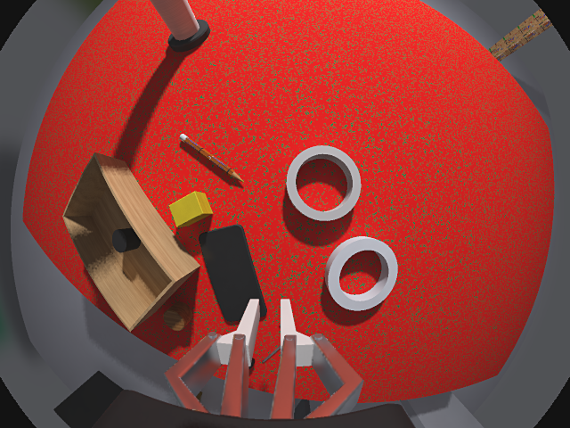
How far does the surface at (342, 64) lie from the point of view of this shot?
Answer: 279 mm.
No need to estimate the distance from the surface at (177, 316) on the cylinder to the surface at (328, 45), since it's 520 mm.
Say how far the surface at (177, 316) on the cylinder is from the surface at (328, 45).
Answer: 520 mm.
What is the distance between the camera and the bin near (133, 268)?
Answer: 282 mm.
